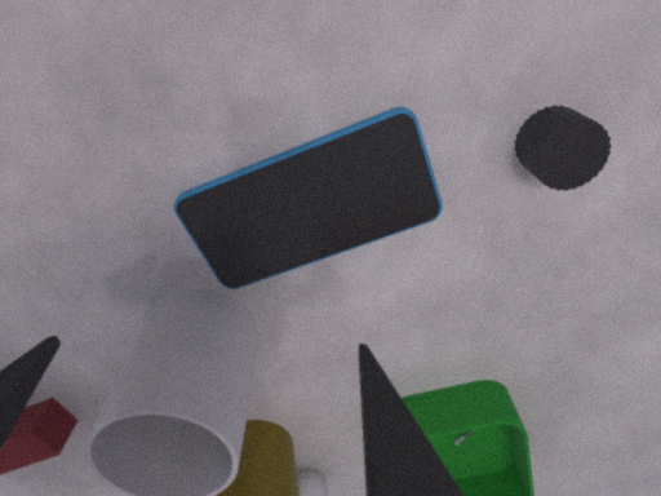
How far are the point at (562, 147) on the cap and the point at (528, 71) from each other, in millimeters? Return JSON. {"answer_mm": 45}
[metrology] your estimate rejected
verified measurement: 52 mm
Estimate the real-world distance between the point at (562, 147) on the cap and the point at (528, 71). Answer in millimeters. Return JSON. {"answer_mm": 52}
